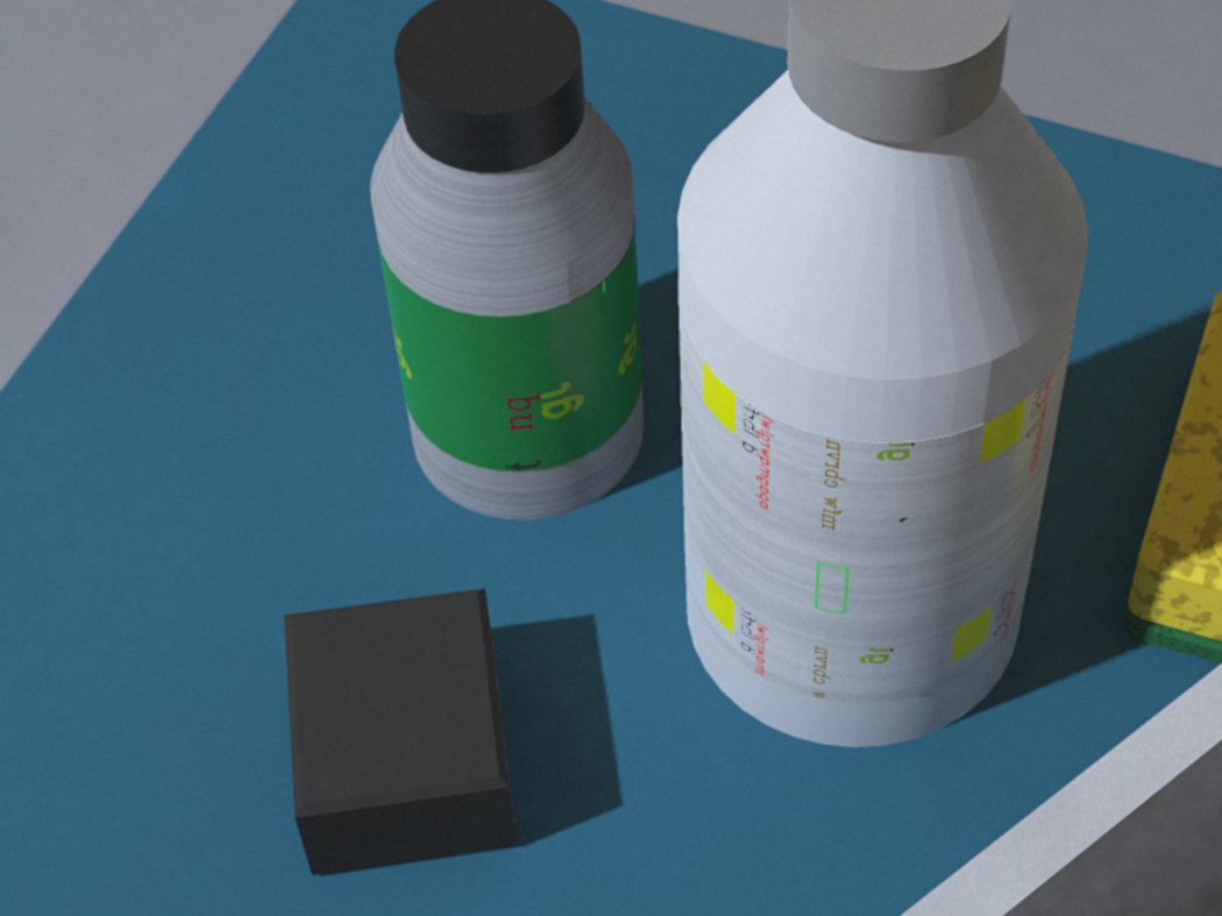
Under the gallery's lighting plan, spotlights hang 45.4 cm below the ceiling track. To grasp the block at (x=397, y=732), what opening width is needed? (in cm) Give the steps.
Distance: about 38.3 cm
Endpoints: (291, 745), (502, 718)
Apparent size = sqrt((502 - 291)^2 + (745 - 718)^2) = 213 px
Focal length: about 2320 px
Physical size = distance * apparent size / focal length = 38.3 * 213 / 2320 = 3.5 cm
